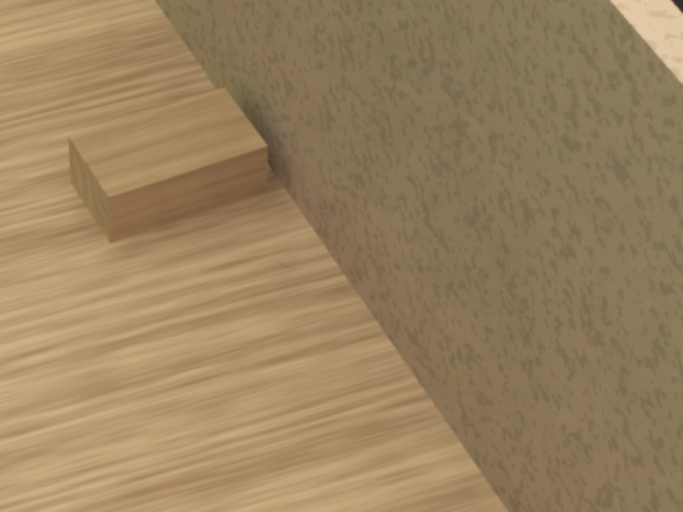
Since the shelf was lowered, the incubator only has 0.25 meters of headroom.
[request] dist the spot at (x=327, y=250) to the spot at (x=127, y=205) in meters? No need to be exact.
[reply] 0.05 meters
